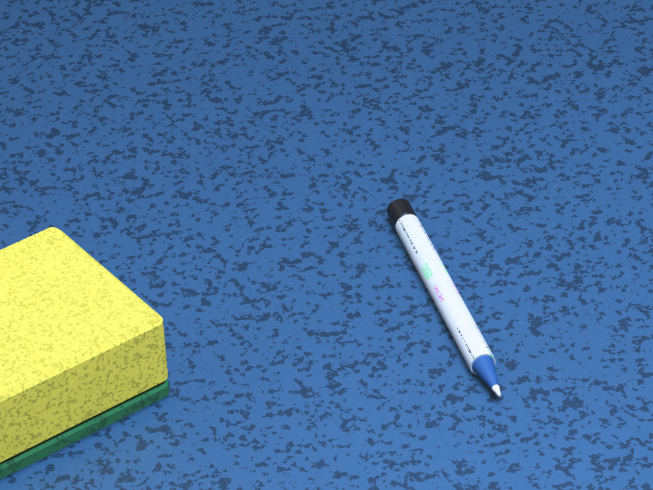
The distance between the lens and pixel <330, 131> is 105.5cm.
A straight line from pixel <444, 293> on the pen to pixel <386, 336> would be 2.6cm long.
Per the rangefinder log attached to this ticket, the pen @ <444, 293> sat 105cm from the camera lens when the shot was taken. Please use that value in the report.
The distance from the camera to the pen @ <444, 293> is 105cm.
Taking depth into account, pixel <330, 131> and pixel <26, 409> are 23.6cm apart.
